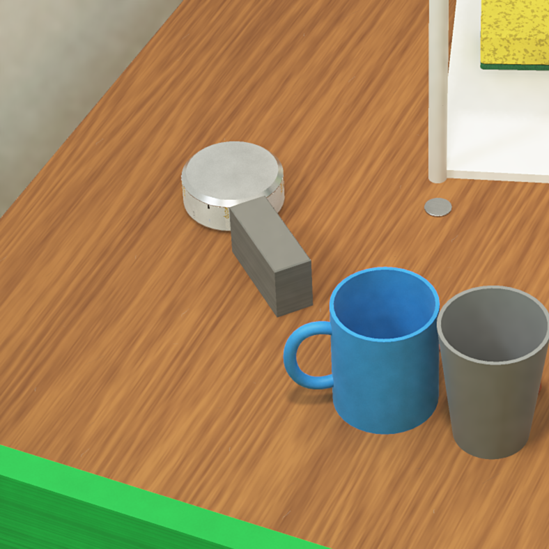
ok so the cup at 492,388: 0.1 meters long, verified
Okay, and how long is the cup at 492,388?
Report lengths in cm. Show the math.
Real size = 10.0 cm (from the question)
Answer: 10.0 cm
